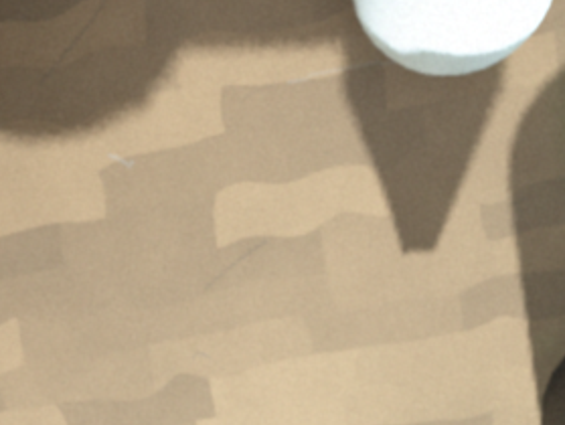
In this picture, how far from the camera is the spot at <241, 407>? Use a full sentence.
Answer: The camera sees the spot at <241, 407> at a depth of 19.2 centimetres.
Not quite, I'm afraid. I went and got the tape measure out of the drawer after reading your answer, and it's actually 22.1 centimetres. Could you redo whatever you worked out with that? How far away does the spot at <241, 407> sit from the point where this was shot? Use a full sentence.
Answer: The camera is separated from the spot at <241, 407> by 22.1 centimetres.
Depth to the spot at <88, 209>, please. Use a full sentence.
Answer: The spot at <88, 209> has a depth from the camera of 20.3 centimetres.
